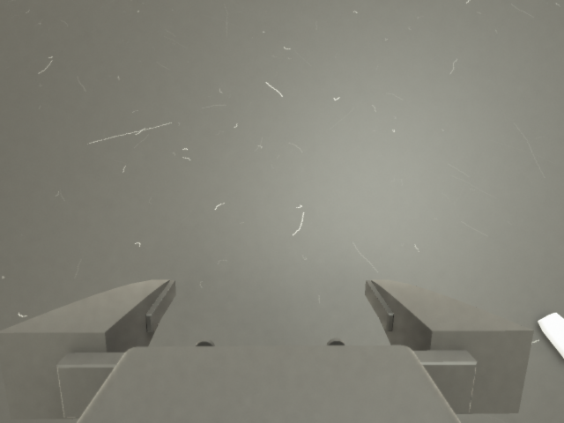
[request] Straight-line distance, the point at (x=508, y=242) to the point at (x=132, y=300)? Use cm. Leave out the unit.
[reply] 25.9
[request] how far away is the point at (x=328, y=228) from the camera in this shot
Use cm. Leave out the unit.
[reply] 26.7
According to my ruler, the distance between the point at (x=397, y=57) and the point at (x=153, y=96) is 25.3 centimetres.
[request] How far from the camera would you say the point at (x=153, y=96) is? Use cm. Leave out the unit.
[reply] 34.3
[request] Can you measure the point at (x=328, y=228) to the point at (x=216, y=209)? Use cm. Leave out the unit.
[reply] 9.4
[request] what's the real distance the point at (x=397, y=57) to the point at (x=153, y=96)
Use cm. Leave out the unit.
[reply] 25.3
